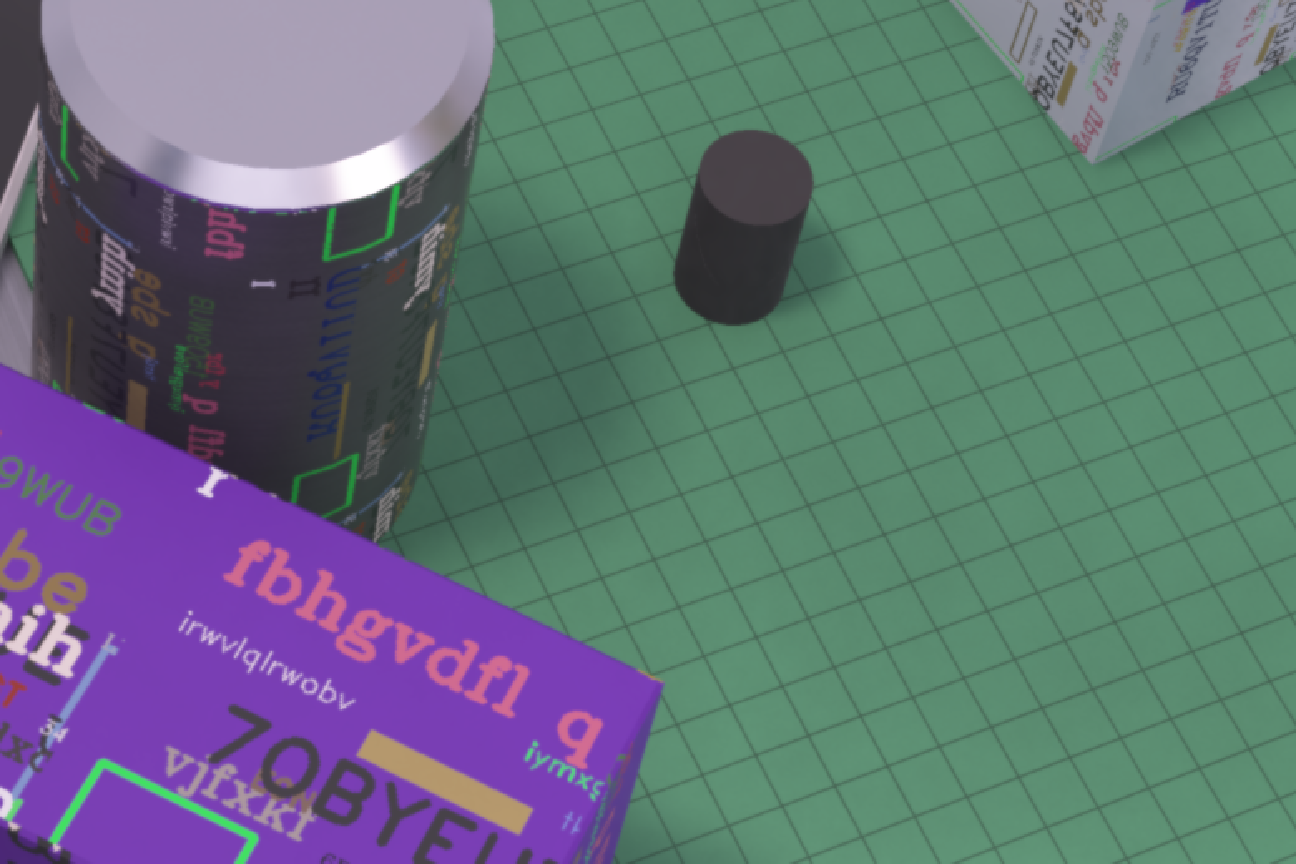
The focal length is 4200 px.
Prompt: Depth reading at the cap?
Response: Approx. 70.8 centimetres

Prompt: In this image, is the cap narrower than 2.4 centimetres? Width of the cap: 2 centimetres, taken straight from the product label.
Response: Yes

